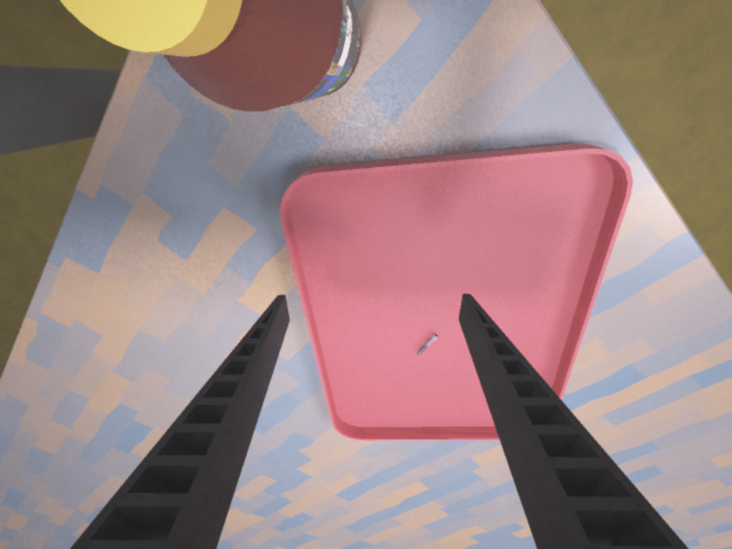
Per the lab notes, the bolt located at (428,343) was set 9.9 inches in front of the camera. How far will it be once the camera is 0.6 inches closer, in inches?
9.3 inches
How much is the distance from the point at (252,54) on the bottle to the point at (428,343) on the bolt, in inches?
8.7 inches
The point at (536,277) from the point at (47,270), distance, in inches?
14.3 inches
